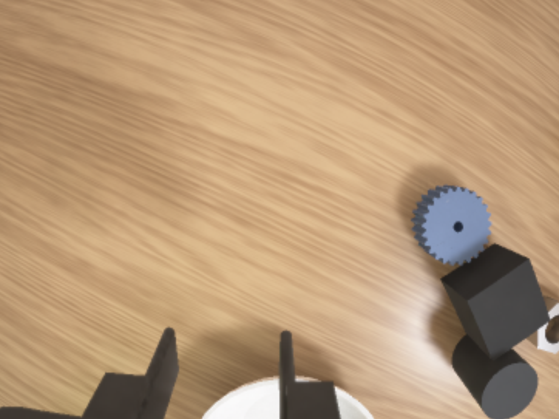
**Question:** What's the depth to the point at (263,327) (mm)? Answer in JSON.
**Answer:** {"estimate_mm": 242}

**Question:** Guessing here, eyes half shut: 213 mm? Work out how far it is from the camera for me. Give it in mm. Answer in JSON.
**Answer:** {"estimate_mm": 242}

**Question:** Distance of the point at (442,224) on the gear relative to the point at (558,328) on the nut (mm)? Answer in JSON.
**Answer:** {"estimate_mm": 127}

